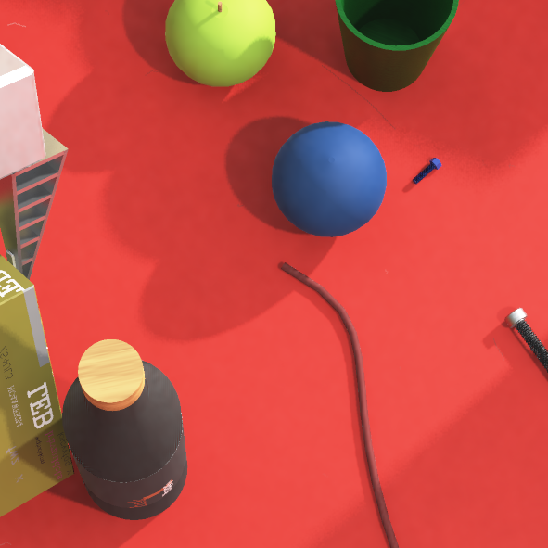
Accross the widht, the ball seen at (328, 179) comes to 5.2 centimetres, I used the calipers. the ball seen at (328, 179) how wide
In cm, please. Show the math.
Real size ≈ 5.2 cm (given)
Answer: 5.2 cm
